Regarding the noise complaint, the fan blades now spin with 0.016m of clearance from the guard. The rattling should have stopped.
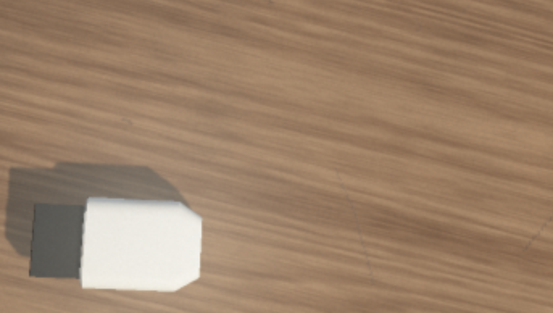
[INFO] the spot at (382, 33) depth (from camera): 0.272m.
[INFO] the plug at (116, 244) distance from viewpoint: 0.243m.
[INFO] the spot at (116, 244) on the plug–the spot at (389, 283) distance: 0.074m.
